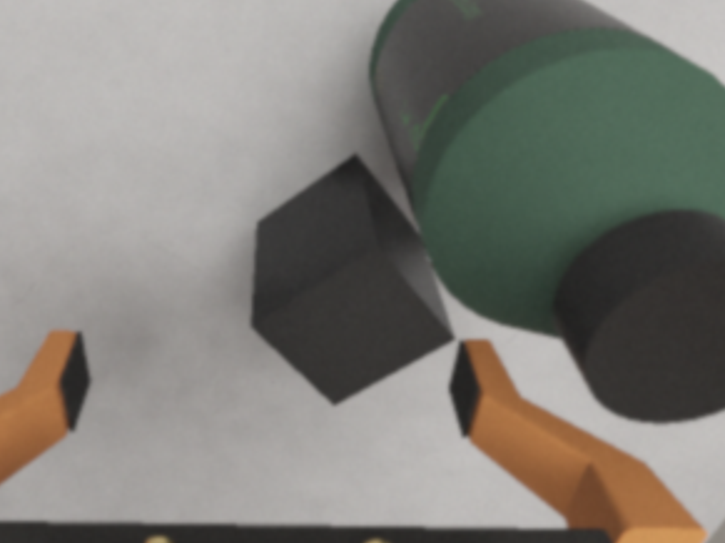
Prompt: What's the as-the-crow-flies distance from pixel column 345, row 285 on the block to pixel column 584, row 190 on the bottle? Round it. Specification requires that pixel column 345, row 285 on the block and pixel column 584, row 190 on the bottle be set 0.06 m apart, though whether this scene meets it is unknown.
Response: About 0.08 m

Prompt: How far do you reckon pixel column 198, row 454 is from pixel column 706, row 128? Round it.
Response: About 0.25 m

